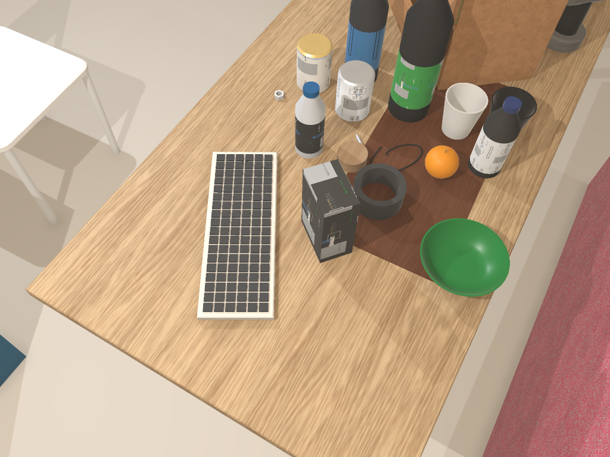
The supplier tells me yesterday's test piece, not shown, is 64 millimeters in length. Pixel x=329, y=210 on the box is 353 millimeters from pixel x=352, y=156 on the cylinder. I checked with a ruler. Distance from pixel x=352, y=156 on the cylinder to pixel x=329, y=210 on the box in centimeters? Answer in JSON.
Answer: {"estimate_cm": 35.3}
